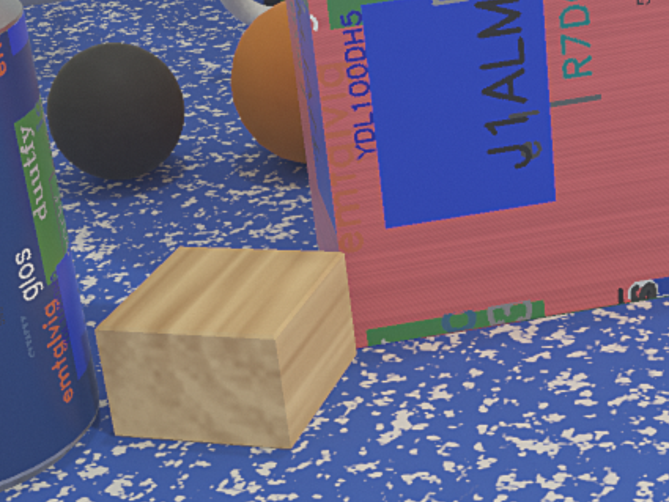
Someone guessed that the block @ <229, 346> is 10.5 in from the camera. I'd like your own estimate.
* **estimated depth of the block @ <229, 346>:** 14.6 in
